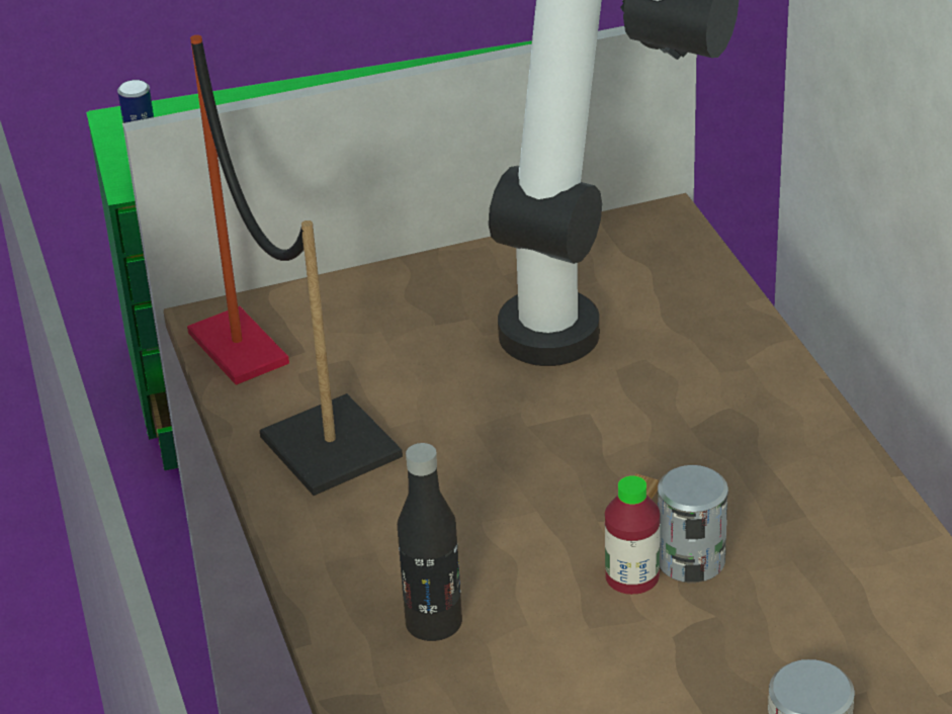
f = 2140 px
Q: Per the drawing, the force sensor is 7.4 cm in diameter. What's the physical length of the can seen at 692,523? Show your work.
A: Depth ≈ 228.6 cm
Endpoints: (692, 465), (692, 582)
Size in pixels = 582 − 465 = 117 px
Real size = depth × size in pixels ÷ focal length = 228.6 × 117 ÷ 2140 = 12.5 cm
